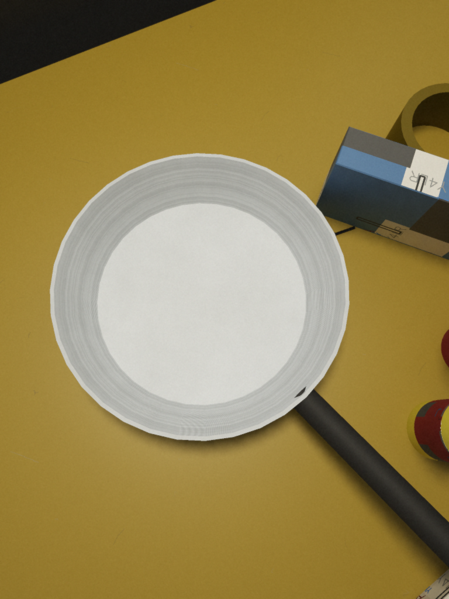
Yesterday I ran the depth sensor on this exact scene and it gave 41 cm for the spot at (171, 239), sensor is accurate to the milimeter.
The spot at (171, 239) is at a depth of 41 cm.
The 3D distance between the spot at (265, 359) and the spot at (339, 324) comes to 7.1 cm.
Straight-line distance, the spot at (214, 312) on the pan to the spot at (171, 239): 7.9 cm.
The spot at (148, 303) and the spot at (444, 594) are 31.7 cm apart.
